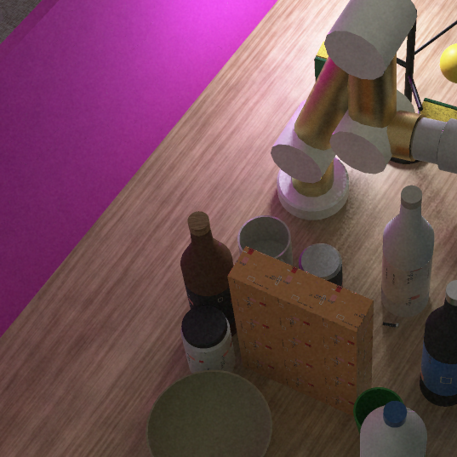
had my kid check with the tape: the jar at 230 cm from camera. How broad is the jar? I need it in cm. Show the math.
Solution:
Depth = 230.0 cm (your figure)
Edge pixels: (183, 344), (230, 336)
Size in pixels = √((230 - 183)² + (344 - 336)²) = 48 px
Focal length ≈ 1300 px
Physical size = depth × size in pixels / focal length = 230.0 × 48 / 1300 = 8.5 cm
